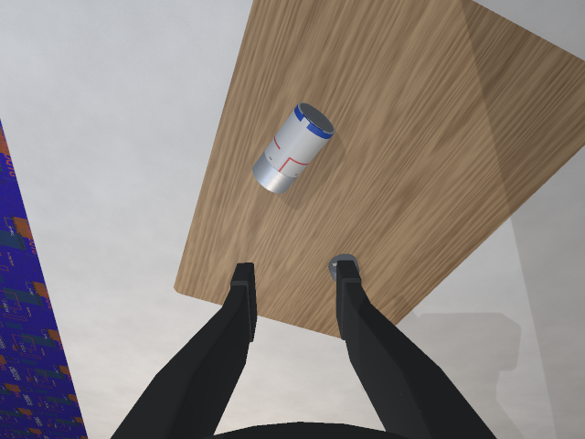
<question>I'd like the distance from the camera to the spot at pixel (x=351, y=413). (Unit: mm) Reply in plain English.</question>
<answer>The spot at pixel (x=351, y=413) is at a depth of 467 mm.</answer>
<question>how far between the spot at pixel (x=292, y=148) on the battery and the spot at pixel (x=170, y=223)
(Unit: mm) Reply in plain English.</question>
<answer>The vector from the spot at pixel (x=292, y=148) on the battery to the spot at pixel (x=170, y=223) has a length of 129 mm.</answer>
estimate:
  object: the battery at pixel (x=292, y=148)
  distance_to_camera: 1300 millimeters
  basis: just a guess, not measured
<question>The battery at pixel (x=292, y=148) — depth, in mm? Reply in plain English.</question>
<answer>The distance between the lens and the battery at pixel (x=292, y=148) is 192 mm.</answer>
